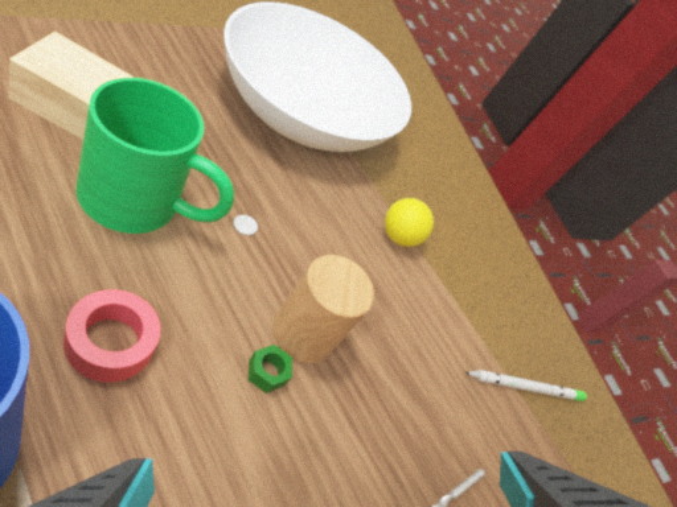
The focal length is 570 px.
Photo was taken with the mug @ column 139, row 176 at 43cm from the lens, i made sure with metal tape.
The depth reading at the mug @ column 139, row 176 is 43cm.
